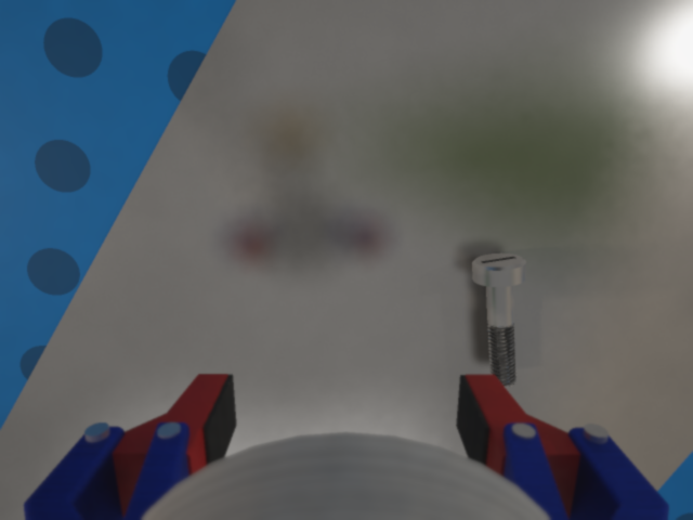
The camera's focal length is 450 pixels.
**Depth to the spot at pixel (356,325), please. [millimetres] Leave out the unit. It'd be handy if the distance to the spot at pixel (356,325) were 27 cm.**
215

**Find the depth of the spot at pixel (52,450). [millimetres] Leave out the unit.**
214

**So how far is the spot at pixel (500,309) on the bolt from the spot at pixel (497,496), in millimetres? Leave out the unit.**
157

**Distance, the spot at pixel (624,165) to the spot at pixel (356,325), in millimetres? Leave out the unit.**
144

